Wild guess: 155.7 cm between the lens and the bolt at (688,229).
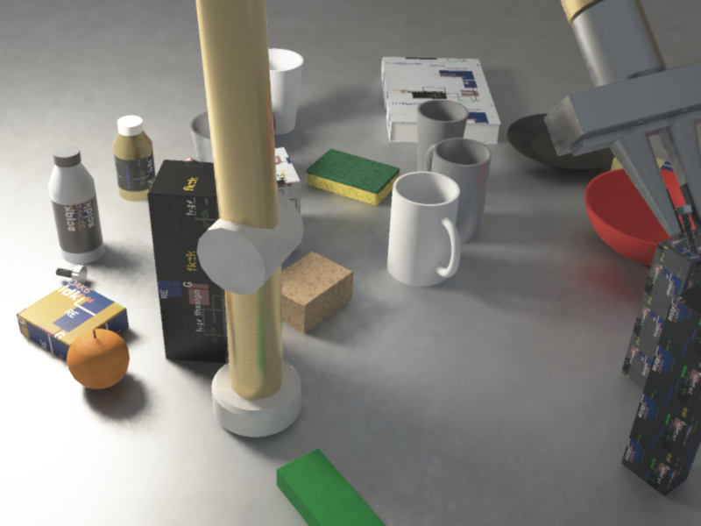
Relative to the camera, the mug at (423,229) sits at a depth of 101.5 cm.
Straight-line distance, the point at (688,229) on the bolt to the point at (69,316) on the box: 63 cm.
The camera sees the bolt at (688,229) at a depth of 60.3 cm.
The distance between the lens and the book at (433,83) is 144.2 cm.
